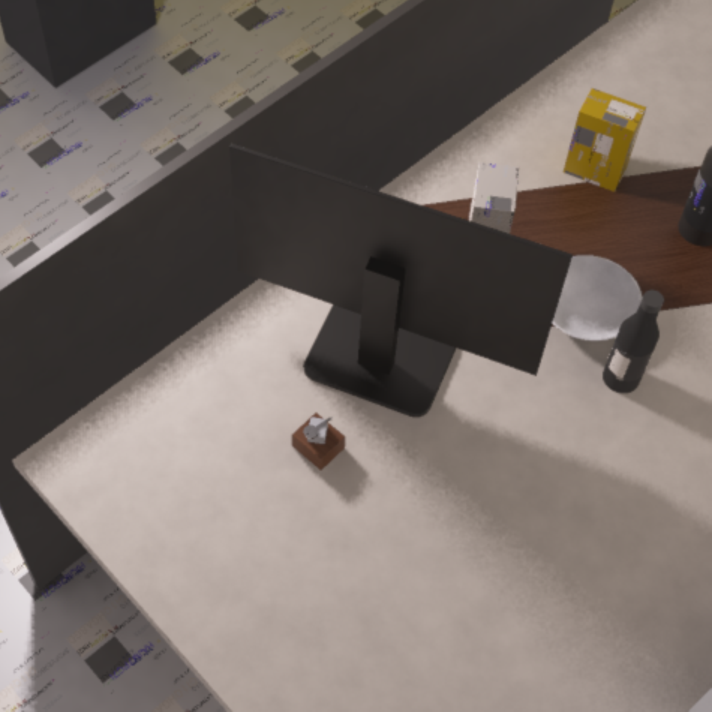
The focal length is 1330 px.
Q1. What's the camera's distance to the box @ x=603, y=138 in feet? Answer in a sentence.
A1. Along the camera's viewing axis, the box @ x=603, y=138 is 7.5 feet out.

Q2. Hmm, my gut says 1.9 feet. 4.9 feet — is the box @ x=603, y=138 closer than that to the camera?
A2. no

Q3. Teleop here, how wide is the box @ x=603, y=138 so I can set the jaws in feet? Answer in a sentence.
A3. The width across the box @ x=603, y=138 works out to 0.3 feet.

